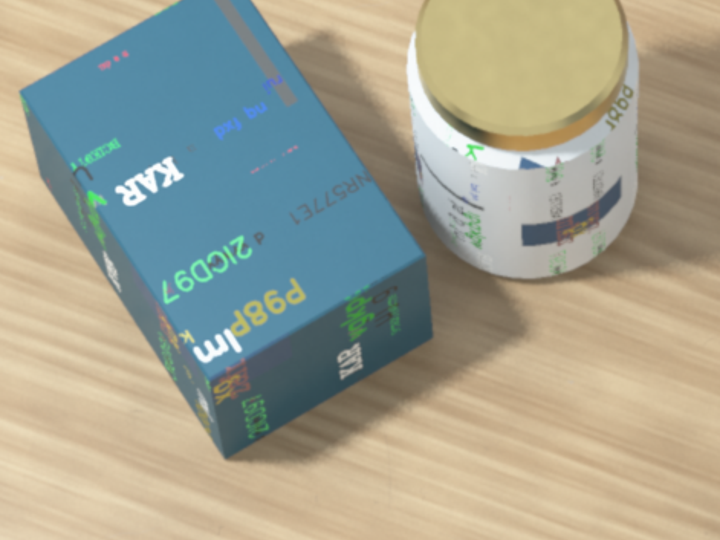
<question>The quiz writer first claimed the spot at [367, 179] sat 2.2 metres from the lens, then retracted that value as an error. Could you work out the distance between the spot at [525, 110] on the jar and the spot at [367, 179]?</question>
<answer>0.07 metres</answer>
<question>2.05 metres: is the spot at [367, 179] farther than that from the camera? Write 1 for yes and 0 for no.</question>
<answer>0</answer>
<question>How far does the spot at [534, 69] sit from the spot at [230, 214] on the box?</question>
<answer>0.11 metres</answer>
